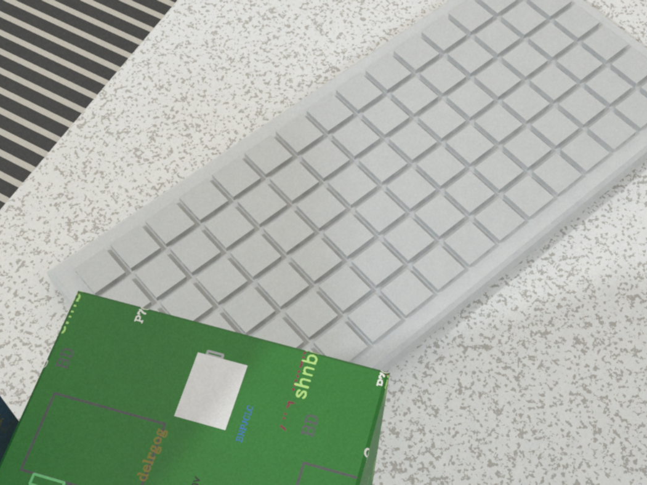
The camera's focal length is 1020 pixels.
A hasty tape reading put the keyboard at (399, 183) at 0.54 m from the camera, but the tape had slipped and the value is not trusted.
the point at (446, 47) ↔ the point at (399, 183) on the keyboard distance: 0.08 m
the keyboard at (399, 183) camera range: 0.47 m
